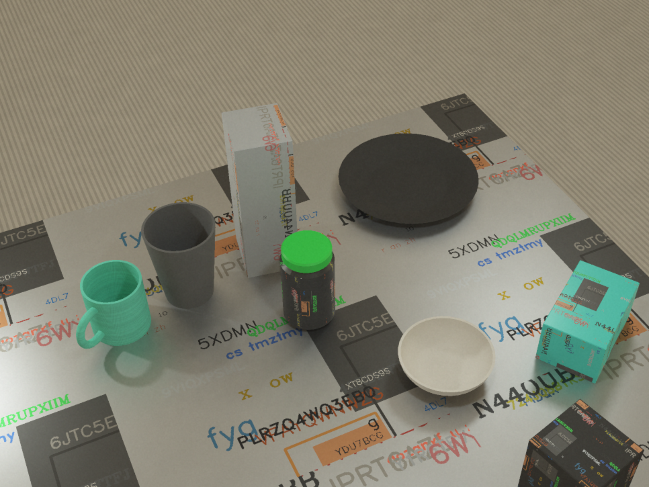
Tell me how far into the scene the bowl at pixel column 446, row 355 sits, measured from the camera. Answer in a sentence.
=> Its depth is about 108.5 centimeters.
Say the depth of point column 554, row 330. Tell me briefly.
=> 103.7 centimeters, roughly.
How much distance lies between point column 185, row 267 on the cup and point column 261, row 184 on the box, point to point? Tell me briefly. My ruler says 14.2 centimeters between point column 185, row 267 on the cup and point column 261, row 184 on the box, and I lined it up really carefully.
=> 14.2 centimeters, as you mentioned.
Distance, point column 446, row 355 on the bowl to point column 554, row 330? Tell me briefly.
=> Straight line: 13.9 centimeters.
